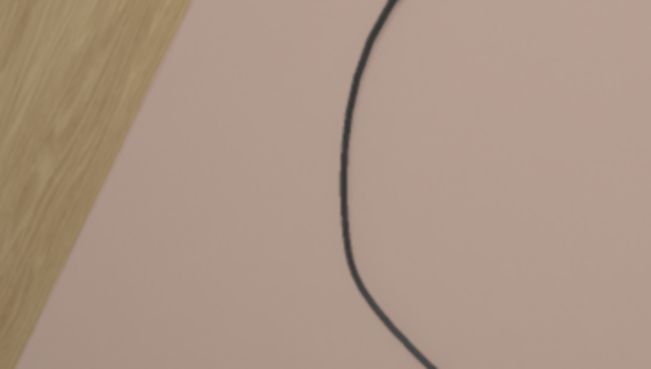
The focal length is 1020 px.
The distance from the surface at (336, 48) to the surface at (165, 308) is 14.7 cm.
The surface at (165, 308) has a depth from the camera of 46.5 cm.
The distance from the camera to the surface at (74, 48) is 154.5 cm.
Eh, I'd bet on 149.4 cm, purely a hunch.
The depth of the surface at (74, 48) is 154.5 cm.
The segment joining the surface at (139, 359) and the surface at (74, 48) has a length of 113.1 cm.
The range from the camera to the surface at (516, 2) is 36 cm.
